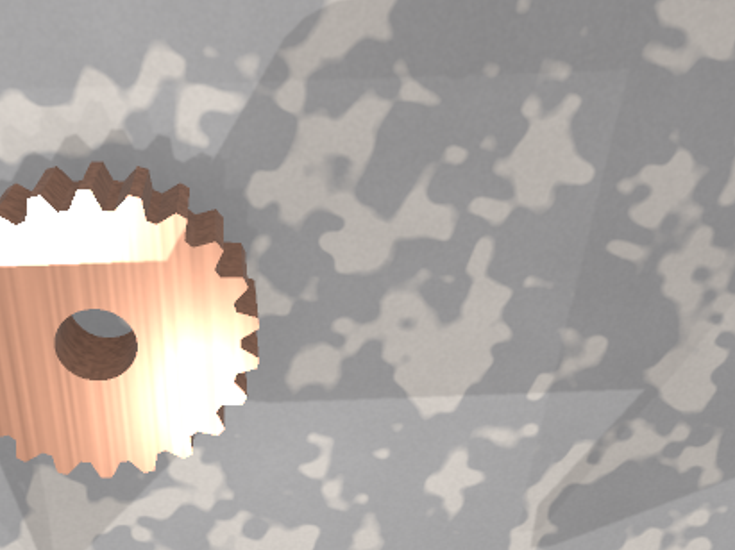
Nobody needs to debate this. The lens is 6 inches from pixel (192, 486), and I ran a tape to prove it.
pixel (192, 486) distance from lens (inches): 6
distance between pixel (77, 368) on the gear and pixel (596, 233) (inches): 3
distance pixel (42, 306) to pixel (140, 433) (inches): 1
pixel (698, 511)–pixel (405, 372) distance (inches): 3
